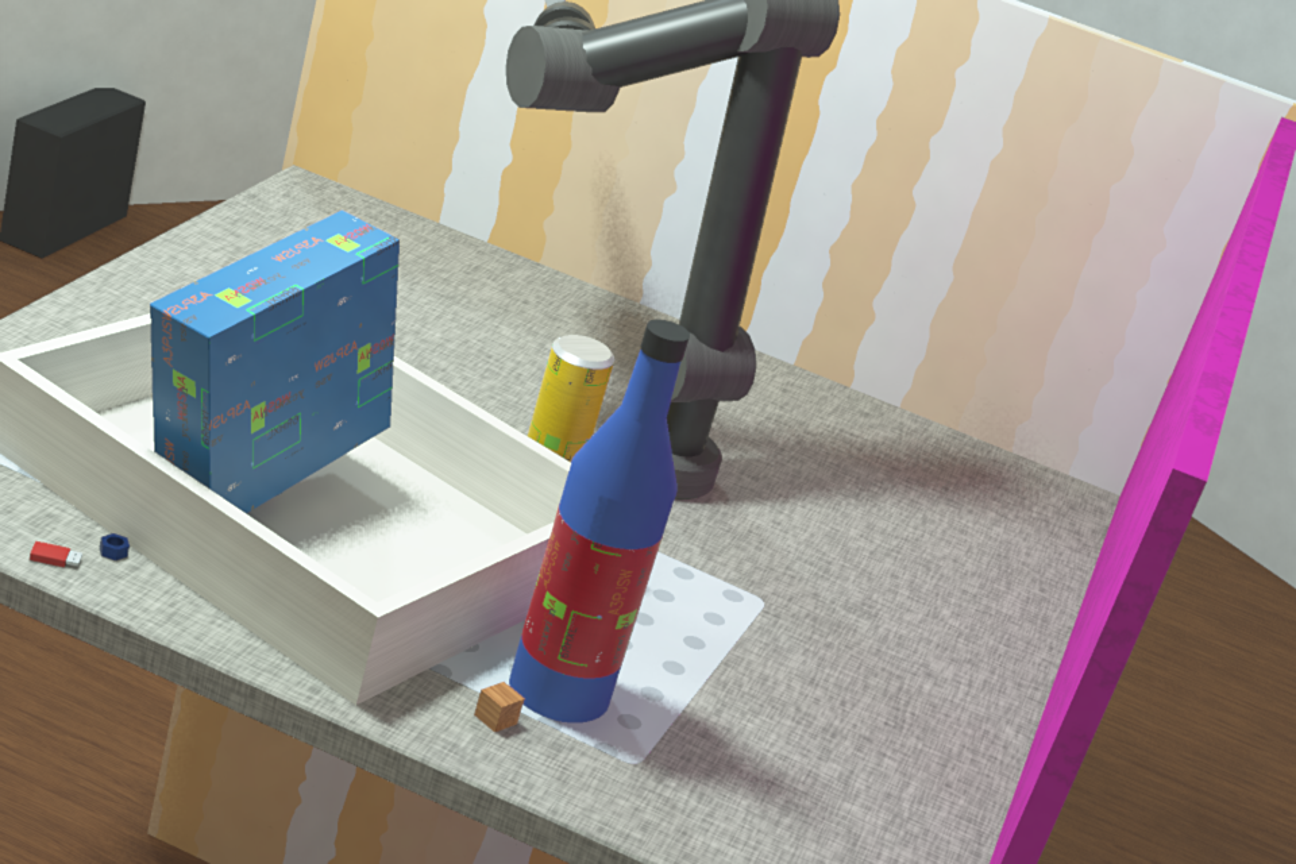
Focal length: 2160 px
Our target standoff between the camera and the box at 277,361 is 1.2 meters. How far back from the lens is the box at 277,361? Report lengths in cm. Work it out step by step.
Actual span ~ 20.9 cm
Edge pixels: (154, 429), (396, 312)
Span in the image = sqrt((396 - 154)**2 + (429 - 312)**2) = 269 px
Distance from the camera = focal length * actual span / span in the image = 2160 * 20.9 / 269 = 167.8 cm
